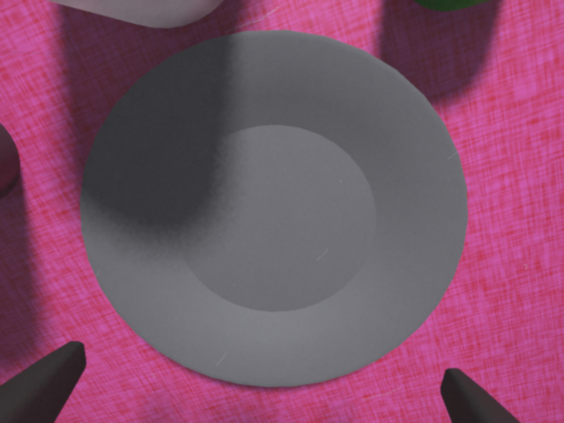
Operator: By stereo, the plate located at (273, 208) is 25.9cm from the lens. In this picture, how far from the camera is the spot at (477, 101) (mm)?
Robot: 239
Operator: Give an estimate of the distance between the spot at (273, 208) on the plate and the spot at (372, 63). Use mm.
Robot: 108
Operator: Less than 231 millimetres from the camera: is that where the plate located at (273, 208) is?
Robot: No
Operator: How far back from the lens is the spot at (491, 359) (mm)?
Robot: 312
